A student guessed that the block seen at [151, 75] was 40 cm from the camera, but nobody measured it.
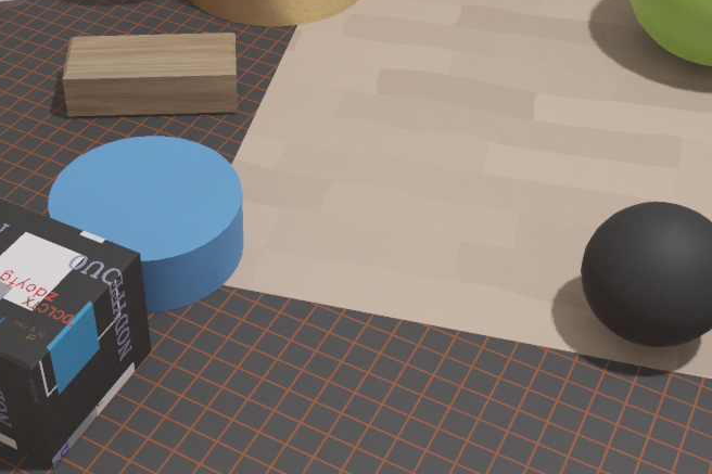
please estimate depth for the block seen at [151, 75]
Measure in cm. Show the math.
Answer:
Real size ≈ 6.1 cm
Edge pixels: (63, 77), (235, 72)
Apparent size = √((235 − 63)² + (77 − 72)²) = 172 px
Focal length ≈ 1050 px
Distance from the camera = focal length × real size ÷ apparent size = 1050 × 6.1 ÷ 172 = 37.2 cm
